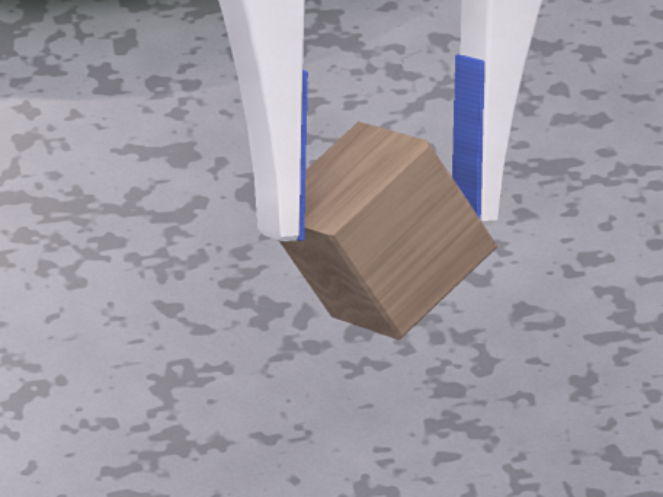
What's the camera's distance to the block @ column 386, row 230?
roughly 91.5 cm
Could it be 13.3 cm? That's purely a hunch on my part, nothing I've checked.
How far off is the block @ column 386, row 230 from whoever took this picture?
roughly 91.5 cm
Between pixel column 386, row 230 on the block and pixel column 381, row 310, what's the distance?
roughly 1.5 cm
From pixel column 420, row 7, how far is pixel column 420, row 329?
roughly 14.7 cm
